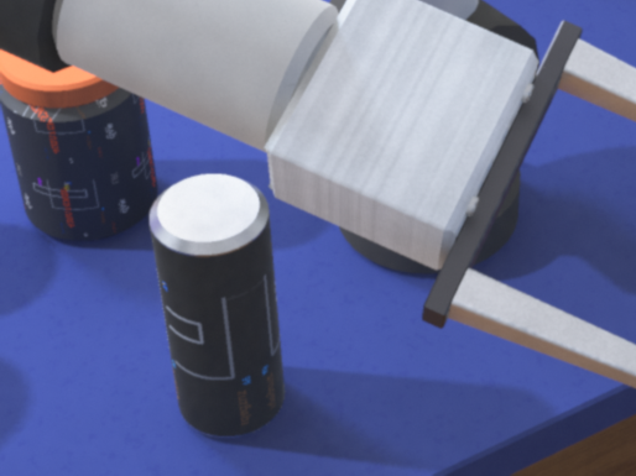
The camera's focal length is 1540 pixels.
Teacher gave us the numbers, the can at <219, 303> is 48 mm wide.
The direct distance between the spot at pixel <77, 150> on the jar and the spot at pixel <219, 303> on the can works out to 155 mm.
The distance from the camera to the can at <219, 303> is 646 mm.
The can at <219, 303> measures 48 mm across.
